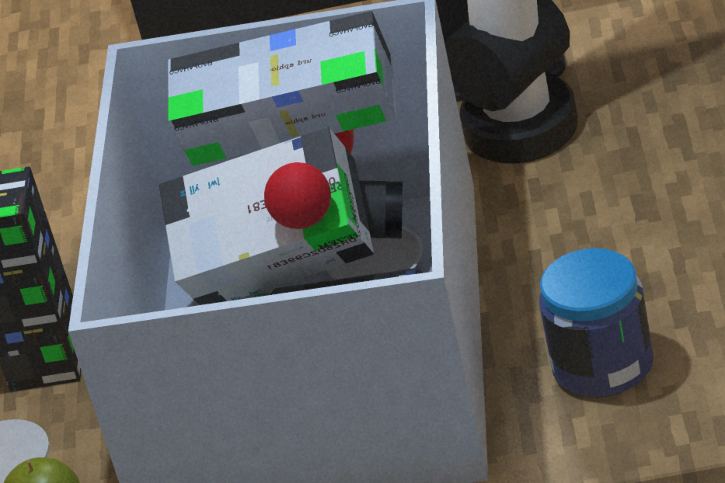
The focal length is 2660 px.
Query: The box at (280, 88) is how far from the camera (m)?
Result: 2.3
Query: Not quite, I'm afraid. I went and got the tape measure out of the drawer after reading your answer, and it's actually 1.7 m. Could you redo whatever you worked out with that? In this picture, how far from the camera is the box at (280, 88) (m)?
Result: 1.7
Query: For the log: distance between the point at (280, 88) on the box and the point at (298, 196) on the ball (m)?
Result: 0.09
